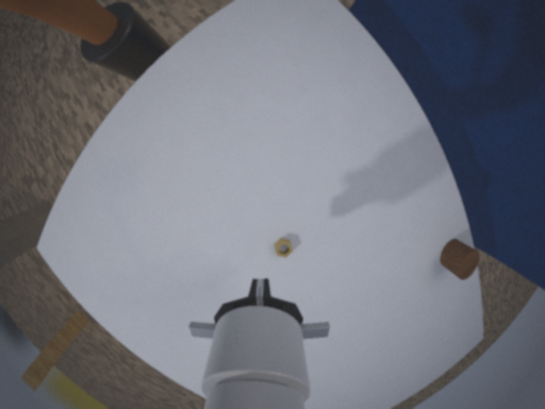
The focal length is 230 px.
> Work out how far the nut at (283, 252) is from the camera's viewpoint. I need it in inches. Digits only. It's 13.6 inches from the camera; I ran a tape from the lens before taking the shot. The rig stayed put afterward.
13.6
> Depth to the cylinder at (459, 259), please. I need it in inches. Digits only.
12.6
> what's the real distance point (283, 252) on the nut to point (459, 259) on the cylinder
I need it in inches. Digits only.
13.5
